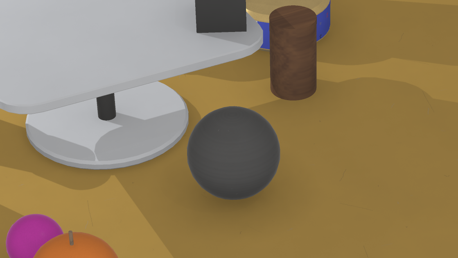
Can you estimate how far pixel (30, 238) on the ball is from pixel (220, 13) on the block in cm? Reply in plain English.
In the real scene, pixel (220, 13) on the block and pixel (30, 238) on the ball are separated by 21.9 cm, point to point.
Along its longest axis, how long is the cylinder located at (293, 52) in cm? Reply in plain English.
The longest visible dimension of the cylinder located at (293, 52) is 7.5 cm.
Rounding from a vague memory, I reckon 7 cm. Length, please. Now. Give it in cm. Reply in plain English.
The longest visible dimension of the cylinder located at (293, 52) is 7.5 cm.
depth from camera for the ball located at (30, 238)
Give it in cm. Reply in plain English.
The camera sees the ball located at (30, 238) at a depth of 102.2 cm.
